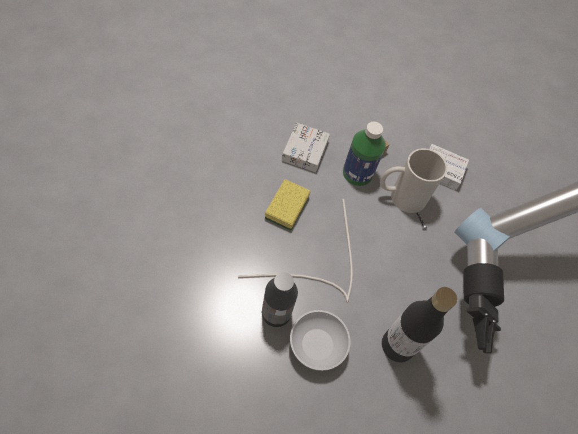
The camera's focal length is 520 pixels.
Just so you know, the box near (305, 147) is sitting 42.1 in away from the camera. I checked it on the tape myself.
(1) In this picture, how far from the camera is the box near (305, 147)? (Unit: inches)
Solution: 42.1
